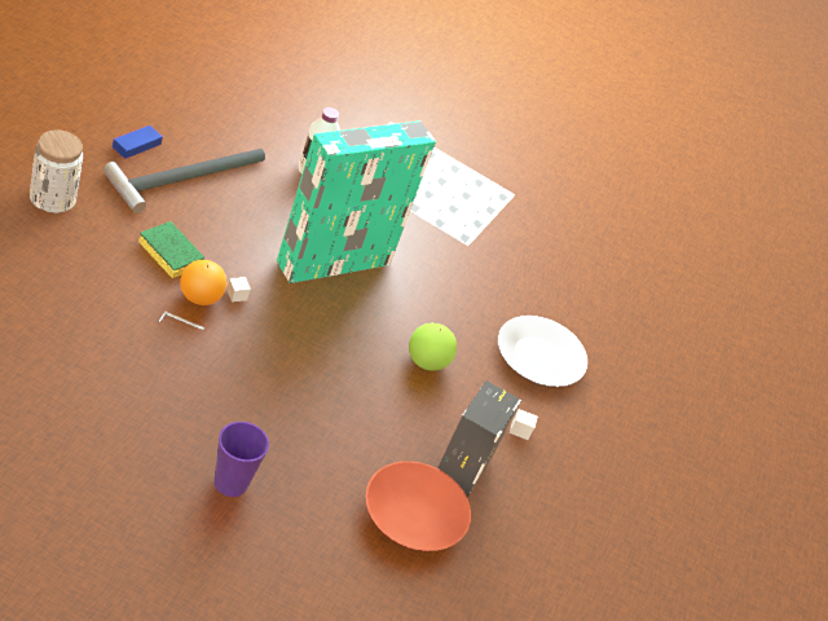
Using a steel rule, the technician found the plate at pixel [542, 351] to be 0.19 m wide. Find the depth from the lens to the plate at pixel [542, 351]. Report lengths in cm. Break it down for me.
Actual span = 19.0 cm (from the question)
Edge pixels: (500, 330), (584, 371)
Span in the image = √((584 − 500)² + (371 − 330)²) = 93 px
Focal length ≈ 1420 px
Distance from the camera = focal length × actual span / span in the image = 1420 × 19.0 / 93 = 290.1 cm
